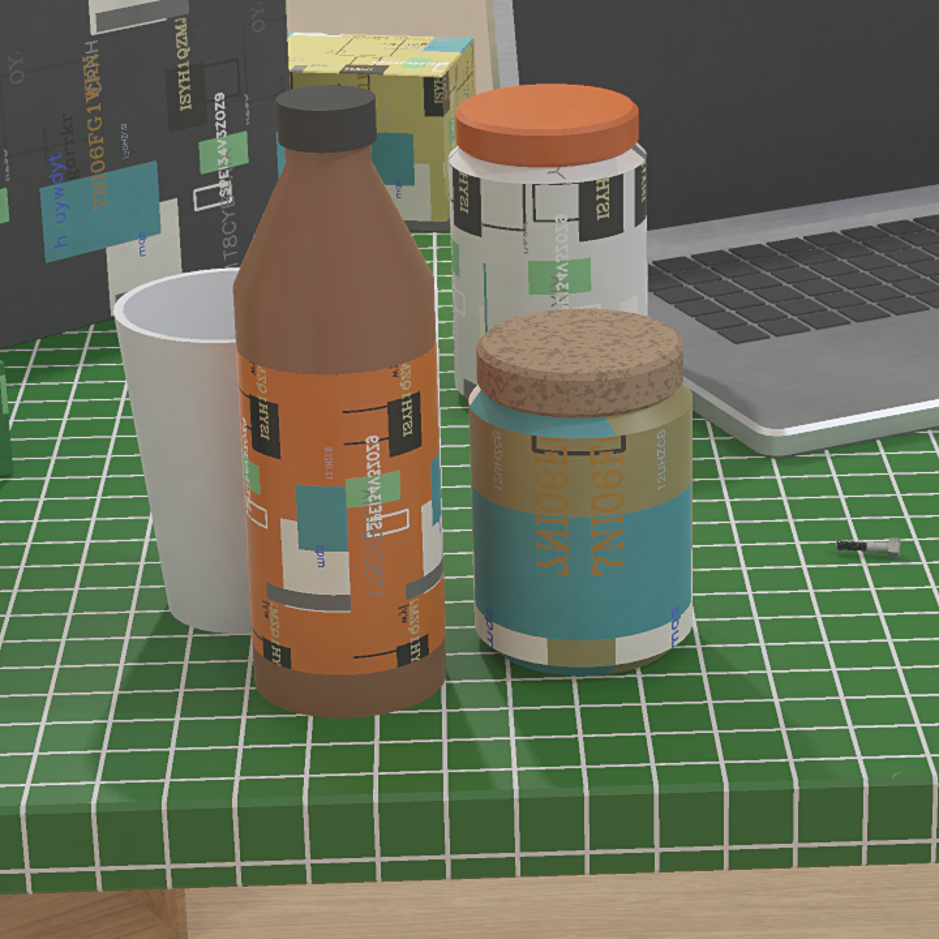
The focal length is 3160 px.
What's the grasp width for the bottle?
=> ~6.1 cm
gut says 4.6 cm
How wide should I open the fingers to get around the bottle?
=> ~6.1 cm
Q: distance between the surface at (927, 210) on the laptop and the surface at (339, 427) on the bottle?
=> ~55.5 cm
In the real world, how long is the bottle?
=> ~19.8 cm
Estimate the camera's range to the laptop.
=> ~145.1 cm
